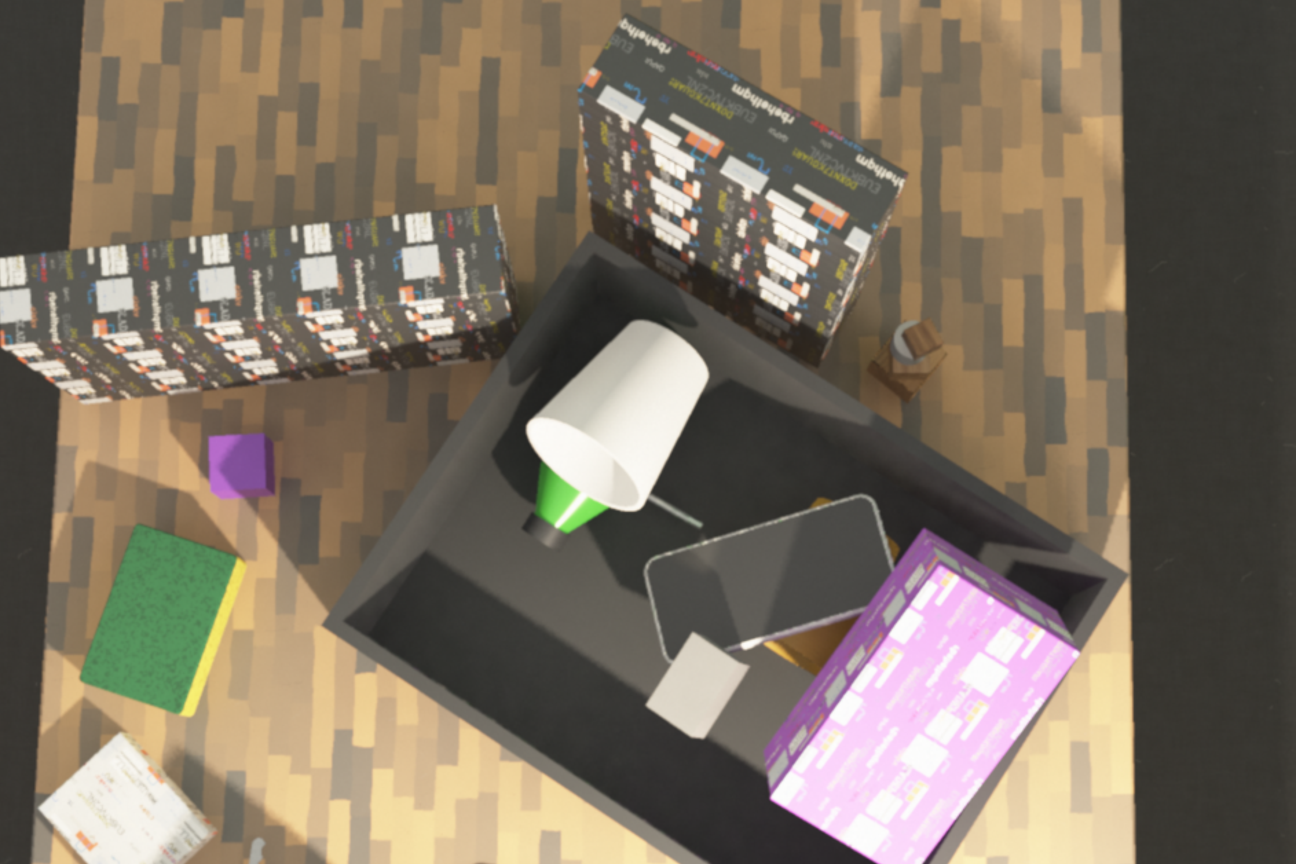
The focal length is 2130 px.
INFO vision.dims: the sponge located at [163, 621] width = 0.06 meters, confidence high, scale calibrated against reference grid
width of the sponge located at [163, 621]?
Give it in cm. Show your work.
Real span ≈ 6.0 cm (from the question)
So the width is 6.0 cm.
